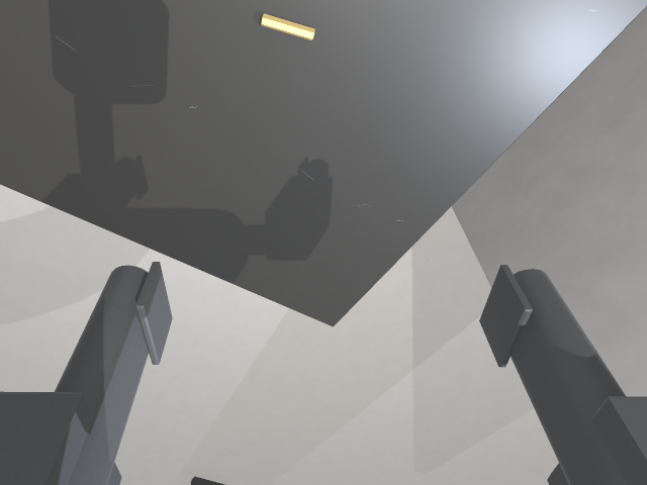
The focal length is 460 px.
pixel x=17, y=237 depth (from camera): 143.9 cm
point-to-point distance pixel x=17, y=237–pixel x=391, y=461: 205.1 cm
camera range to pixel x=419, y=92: 29.6 cm
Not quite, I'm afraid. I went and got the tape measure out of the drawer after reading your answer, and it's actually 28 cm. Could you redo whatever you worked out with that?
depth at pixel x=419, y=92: 28 cm
